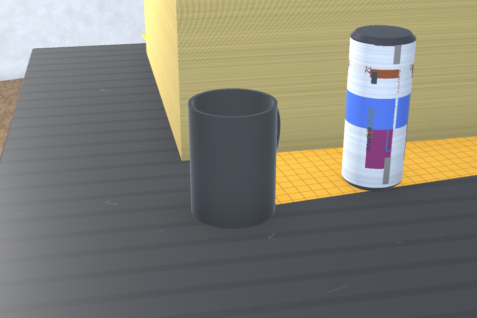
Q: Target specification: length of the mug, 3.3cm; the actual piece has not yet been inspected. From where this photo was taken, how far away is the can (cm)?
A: Approximately 57.5cm
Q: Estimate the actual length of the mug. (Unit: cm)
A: Approximately 11.4cm
